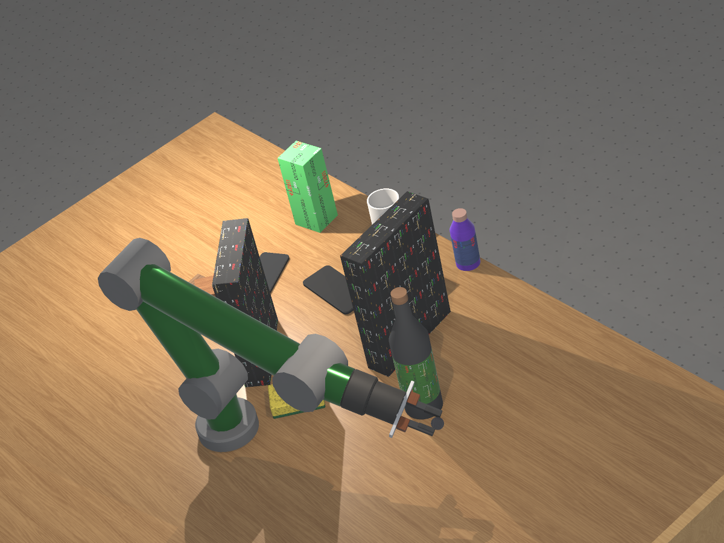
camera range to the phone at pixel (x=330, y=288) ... 344 cm.
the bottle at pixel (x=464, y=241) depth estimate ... 336 cm.
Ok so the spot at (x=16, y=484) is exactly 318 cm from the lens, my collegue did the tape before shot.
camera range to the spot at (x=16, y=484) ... 318 cm.
